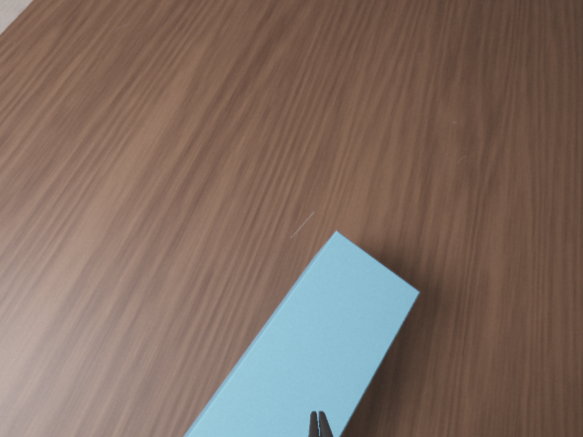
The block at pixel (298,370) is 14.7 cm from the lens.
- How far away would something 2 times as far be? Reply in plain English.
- That would be 29.4 cm.
